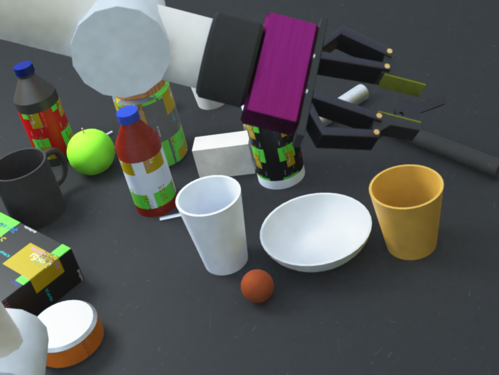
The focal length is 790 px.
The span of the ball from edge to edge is 3.9 centimeters.
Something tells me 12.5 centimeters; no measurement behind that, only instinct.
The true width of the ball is 3.9 centimeters.
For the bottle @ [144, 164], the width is 6.2 centimeters.
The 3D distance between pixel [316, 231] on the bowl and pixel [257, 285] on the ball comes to 14.3 centimeters.
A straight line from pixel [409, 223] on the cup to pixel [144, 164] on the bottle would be 37.8 centimeters long.
